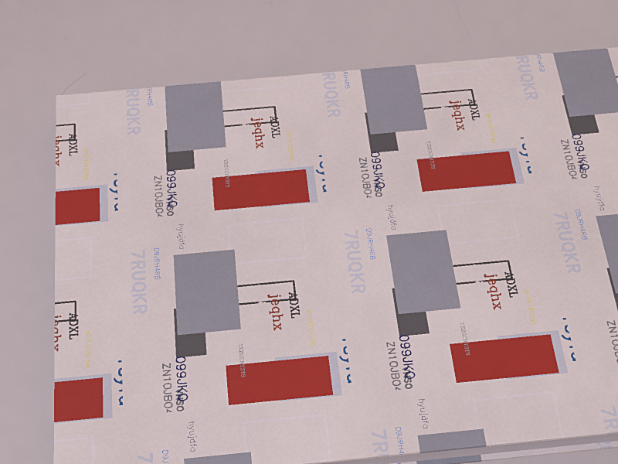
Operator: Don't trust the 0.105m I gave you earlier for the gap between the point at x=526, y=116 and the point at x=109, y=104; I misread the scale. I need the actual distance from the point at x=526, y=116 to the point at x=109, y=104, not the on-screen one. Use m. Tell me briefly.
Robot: approx 0.12m
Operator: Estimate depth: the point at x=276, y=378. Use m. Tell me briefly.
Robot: 0.307m, roughly.
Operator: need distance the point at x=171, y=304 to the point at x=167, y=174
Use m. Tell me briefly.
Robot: 0.041m
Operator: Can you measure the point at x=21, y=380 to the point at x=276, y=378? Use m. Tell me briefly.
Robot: That's roughly 0.069m.
